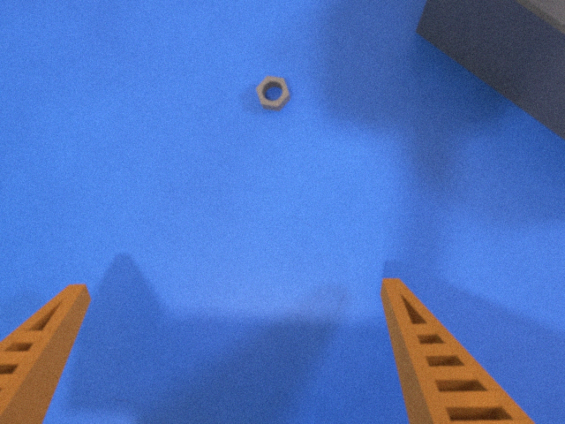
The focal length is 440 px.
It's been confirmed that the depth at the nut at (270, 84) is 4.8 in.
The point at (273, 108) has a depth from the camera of 4.8 in.
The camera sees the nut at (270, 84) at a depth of 4.8 in.
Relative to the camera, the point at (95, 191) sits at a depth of 5 in.
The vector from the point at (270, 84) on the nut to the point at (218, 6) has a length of 1.2 in.
